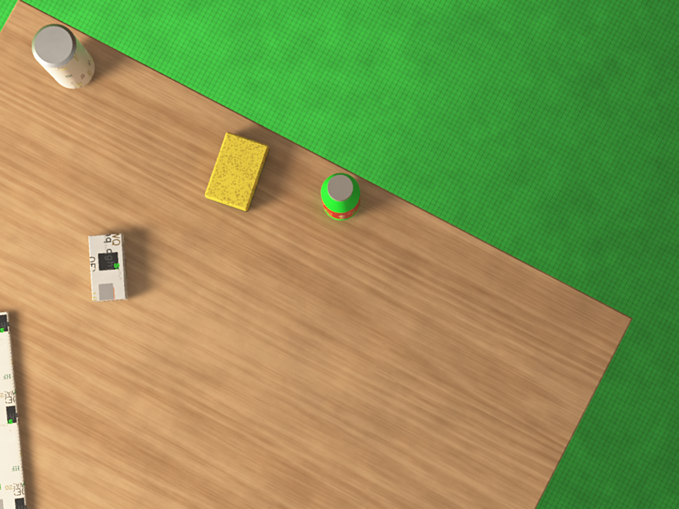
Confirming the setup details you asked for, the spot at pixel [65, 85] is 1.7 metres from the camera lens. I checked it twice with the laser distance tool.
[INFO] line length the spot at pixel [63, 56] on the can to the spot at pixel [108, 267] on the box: 0.24 metres
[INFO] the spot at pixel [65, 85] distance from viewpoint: 1.7 metres
